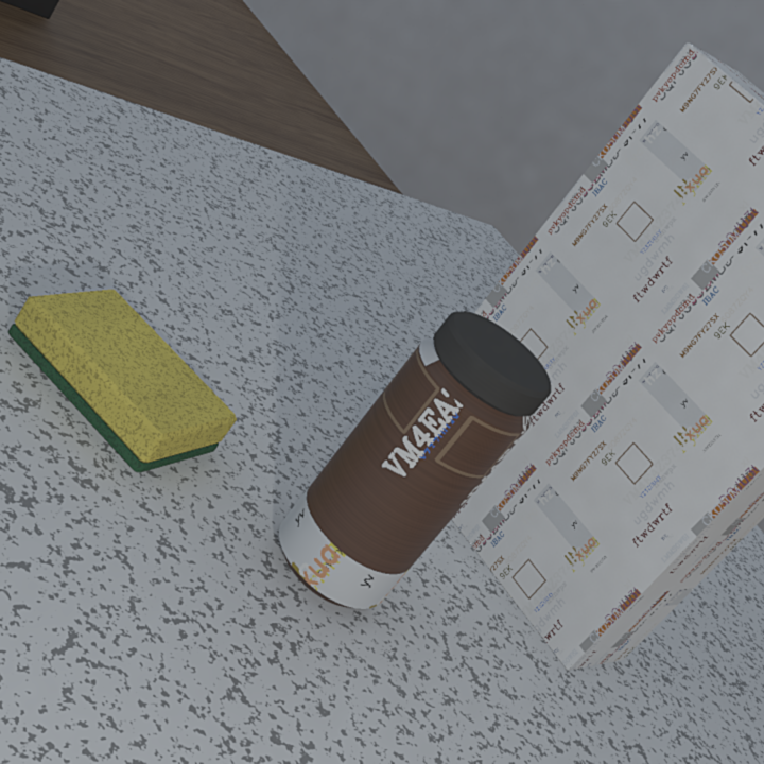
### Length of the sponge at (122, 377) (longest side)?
That's around 0.106 m.

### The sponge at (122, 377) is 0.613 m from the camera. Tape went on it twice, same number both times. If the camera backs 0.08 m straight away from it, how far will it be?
It works out to 0.693 m.

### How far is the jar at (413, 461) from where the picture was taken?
The depth is 0.573 m.

